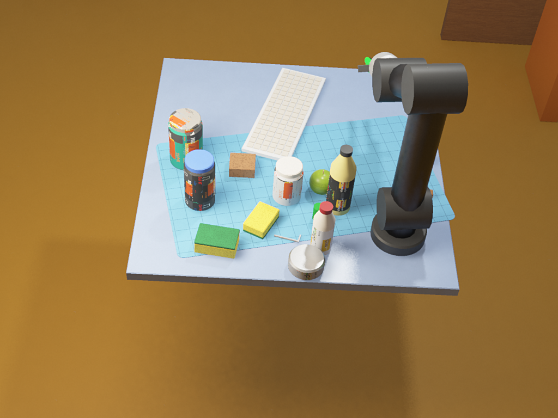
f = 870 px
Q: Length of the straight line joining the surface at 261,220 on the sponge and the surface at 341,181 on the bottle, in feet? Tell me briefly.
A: Close to 0.7 feet.
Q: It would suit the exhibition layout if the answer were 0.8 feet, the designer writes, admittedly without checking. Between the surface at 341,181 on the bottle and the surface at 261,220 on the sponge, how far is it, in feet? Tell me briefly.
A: Around 0.7 feet, point to point.
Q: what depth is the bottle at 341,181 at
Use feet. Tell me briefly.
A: Close to 6.7 feet.
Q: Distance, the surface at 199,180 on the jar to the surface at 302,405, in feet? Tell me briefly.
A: Estimated: 3 feet.
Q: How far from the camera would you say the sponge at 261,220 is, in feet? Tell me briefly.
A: Roughly 6.8 feet from the viewpoint.
